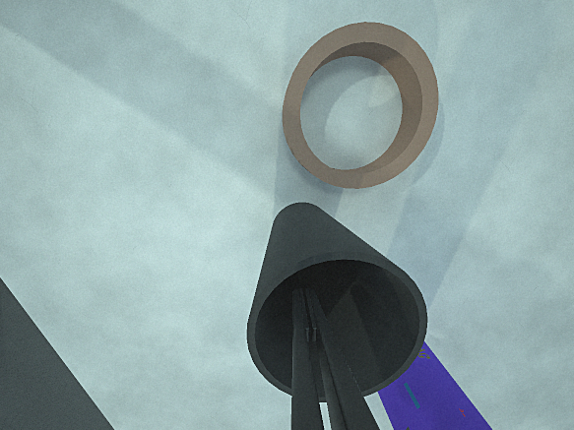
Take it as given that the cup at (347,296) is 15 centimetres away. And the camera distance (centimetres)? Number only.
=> 15
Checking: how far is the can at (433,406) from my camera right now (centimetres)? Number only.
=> 15.9
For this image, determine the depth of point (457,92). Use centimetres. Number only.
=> 18.1
